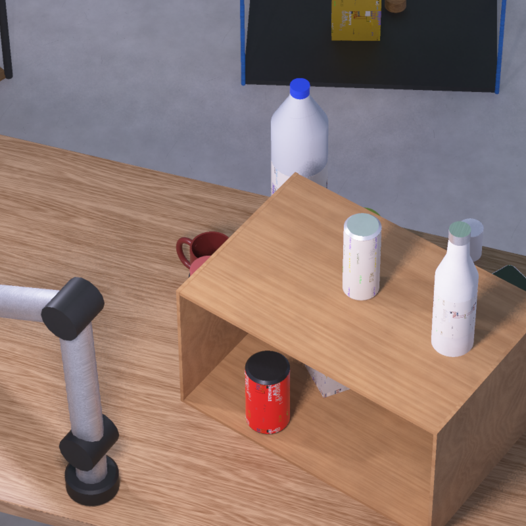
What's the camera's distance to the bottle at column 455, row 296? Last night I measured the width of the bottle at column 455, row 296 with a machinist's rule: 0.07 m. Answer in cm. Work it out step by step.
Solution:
Physical span ~ 7.0 cm (as stated)
Opposite edges: (434, 287), (476, 290)
Apparent span = sqrt((476 - 434)**2 + (290 - 287)**2) = 42 px
Focal length ~ 2800 px
Depth = focal length * physical span / apparent span = 2800 * 7.0 / 42 = 466.7 cm
